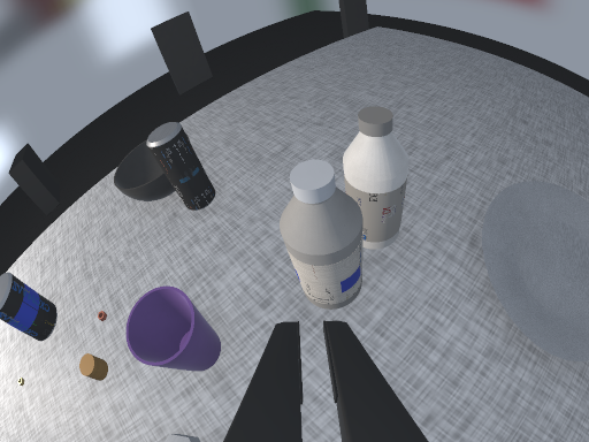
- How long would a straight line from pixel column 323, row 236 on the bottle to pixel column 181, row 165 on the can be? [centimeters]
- 24.5 centimetres
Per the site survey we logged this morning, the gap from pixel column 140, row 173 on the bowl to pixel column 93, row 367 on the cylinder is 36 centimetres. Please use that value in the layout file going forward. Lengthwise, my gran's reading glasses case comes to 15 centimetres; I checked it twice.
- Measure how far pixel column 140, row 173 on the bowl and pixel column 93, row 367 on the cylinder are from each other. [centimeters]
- 36 centimetres
